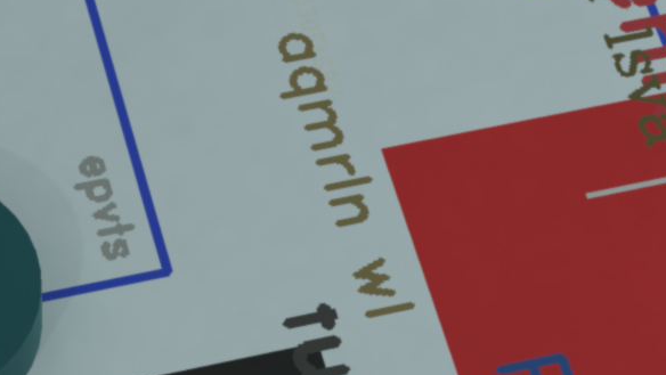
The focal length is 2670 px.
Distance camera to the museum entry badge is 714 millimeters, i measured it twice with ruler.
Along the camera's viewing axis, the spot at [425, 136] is 715 millimeters out.
